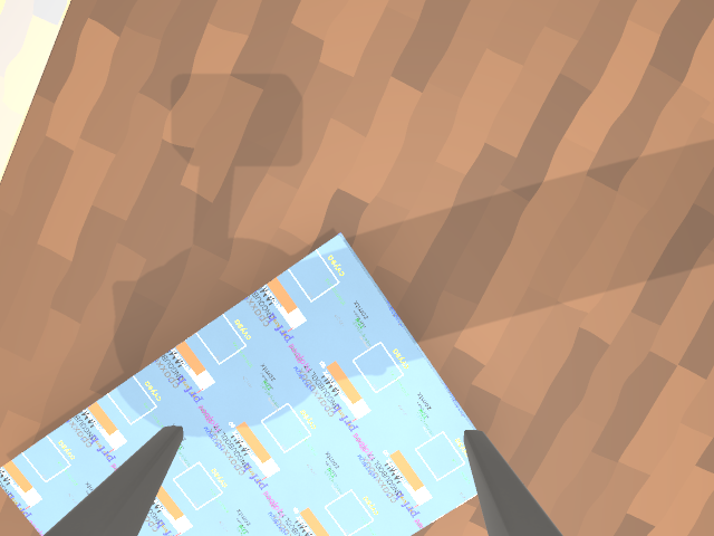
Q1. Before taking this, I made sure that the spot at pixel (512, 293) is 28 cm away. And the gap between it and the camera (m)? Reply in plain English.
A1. The camera sees the spot at pixel (512, 293) at a depth of 0.28 m.

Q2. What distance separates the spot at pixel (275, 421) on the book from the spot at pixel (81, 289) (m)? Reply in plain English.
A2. The direct distance between the spot at pixel (275, 421) on the book and the spot at pixel (81, 289) works out to 0.143 m.

